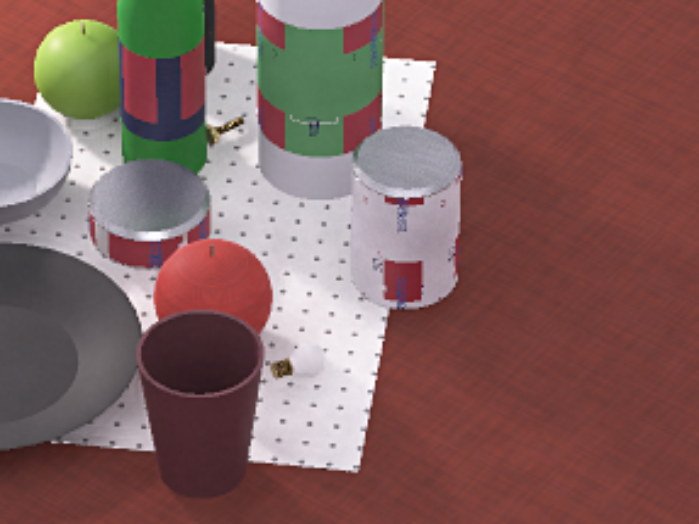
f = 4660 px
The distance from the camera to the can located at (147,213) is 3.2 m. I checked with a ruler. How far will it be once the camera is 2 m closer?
1.2 m
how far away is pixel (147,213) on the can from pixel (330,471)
0.25 m
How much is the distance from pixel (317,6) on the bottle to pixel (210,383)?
0.28 m
